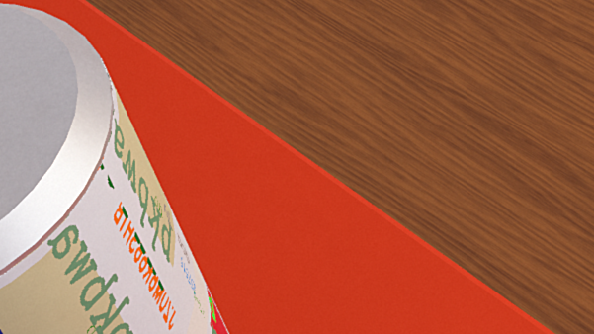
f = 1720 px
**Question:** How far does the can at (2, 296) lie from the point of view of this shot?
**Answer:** 0.248 metres

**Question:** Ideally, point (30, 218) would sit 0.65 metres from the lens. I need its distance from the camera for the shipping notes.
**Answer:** 0.247 metres

